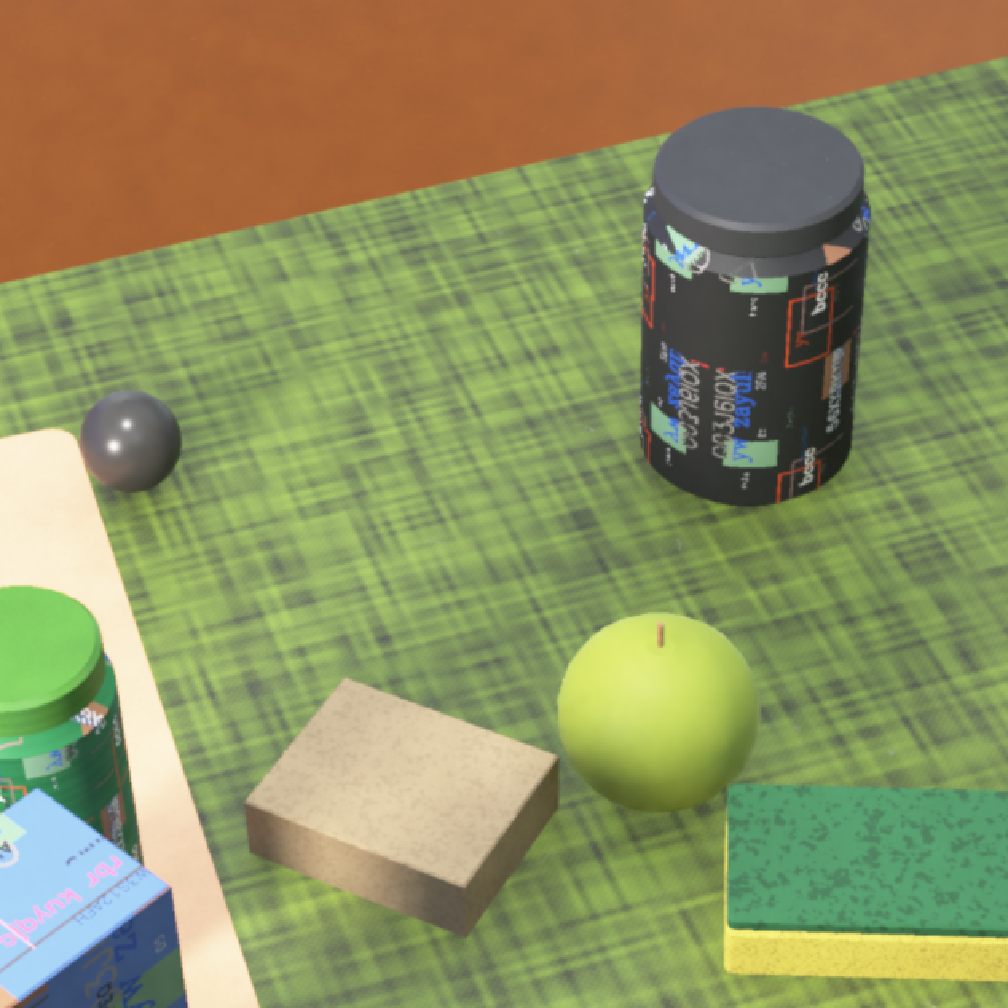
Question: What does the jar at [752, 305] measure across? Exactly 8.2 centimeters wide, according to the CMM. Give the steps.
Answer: Actual size ≈ 8.2 cm (as stated)
No estimate is needed, so the answer is 8.2 cm.
